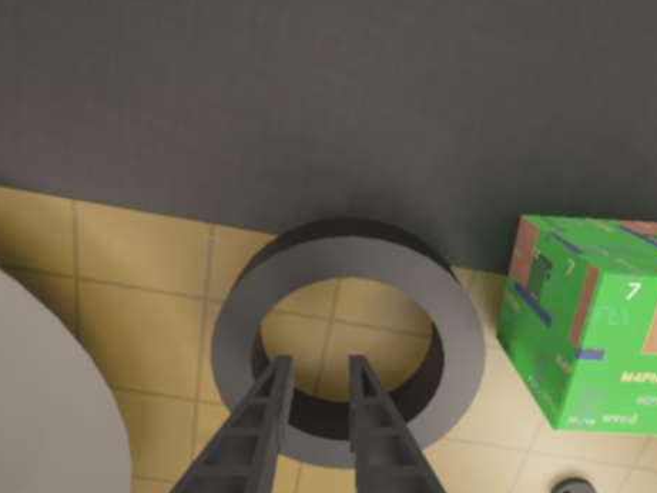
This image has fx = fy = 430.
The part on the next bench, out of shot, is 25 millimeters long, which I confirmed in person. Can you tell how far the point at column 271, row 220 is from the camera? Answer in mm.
Its depth is about 173 millimeters.
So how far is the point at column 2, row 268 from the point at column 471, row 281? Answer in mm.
Around 199 millimeters, point to point.
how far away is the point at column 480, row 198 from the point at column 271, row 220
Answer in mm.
Roughly 84 millimeters.
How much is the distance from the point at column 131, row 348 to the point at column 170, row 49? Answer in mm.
I get 128 millimeters.
